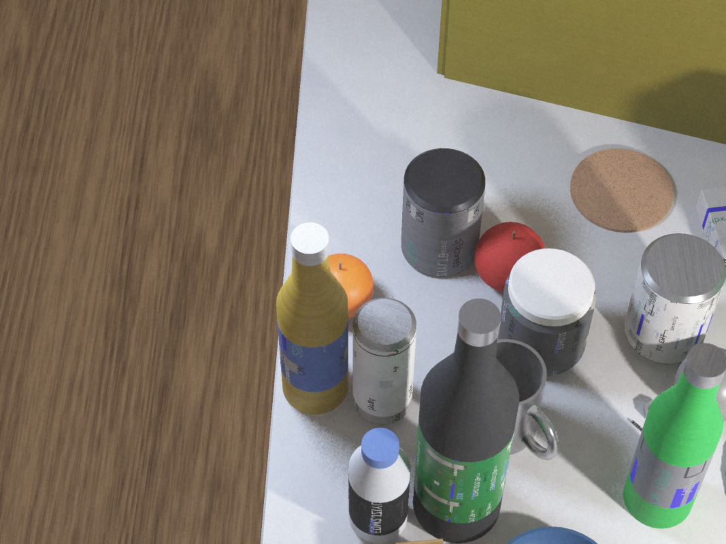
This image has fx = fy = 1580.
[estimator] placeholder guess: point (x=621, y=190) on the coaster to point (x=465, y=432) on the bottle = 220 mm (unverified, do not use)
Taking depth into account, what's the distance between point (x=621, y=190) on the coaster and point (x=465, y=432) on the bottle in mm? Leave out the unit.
452

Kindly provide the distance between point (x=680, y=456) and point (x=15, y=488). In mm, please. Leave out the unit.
1232

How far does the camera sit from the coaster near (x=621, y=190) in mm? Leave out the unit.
1556

